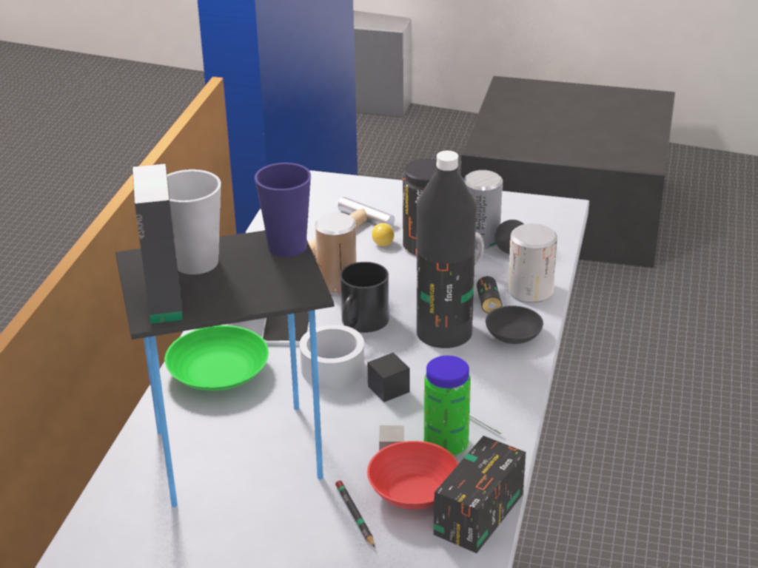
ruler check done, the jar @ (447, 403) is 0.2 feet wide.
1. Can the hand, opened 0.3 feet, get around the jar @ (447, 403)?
Yes.
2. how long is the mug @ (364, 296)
0.4 feet.
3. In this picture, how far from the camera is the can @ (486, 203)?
7.2 feet.
